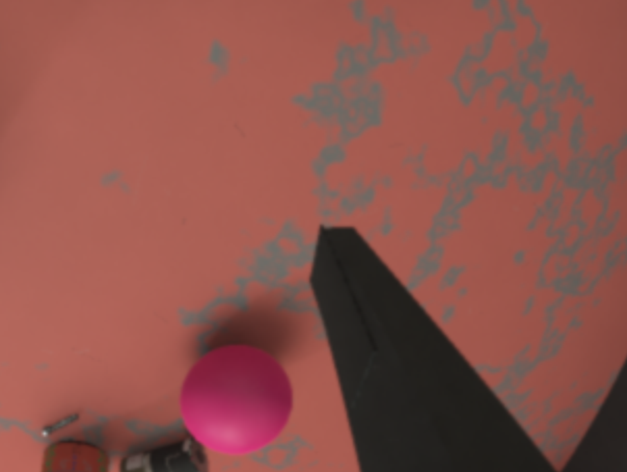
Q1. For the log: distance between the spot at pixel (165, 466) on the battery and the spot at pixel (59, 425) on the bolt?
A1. Approximately 0.083 meters.

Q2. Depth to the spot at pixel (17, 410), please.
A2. The depth is 0.295 meters.

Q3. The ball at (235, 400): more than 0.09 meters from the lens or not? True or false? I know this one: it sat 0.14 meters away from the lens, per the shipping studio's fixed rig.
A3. True

